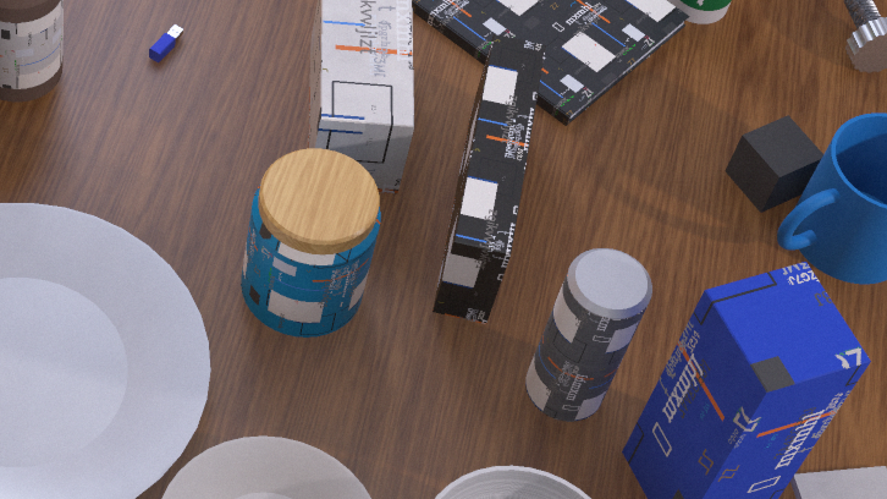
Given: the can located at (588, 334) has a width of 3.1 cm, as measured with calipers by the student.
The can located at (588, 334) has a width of 3.1 cm.
